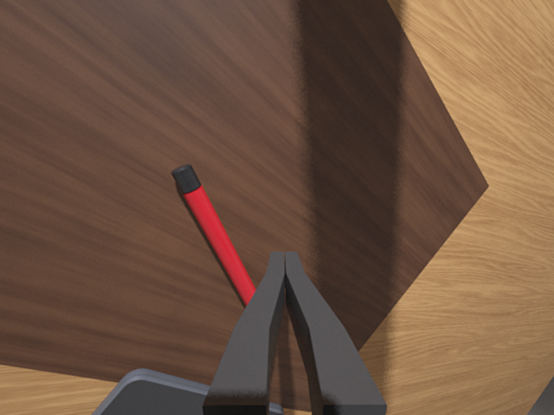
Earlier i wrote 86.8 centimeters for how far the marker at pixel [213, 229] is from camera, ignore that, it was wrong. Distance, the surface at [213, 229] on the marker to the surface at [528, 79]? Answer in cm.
29.8
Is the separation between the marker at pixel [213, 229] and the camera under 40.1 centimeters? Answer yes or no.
Yes
